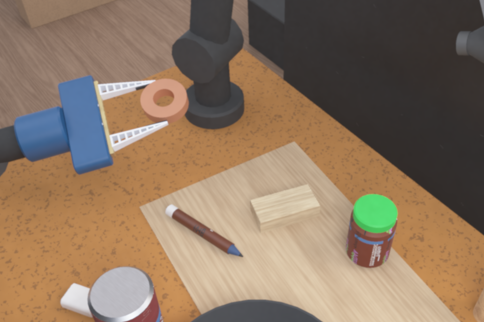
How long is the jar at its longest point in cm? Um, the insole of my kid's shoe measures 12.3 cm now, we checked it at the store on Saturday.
About 10.5 cm.
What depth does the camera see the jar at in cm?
About 72.9 cm.
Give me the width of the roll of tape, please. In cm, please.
About 6.8 cm.
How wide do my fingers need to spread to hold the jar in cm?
About 6 cm.
